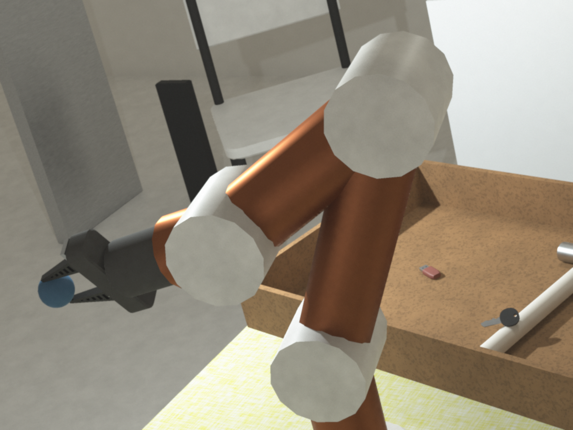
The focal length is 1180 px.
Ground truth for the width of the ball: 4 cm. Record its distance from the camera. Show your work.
True span = 4.0 cm (your figure)
Edge pixels: (39, 296), (74, 289)
Apparent span = √((74 - 39)² + (296 - 289)²) = 36 px
Depth = focal length · true span / apparent span = 1180 · 4.0 / 36 = 131.1 cm
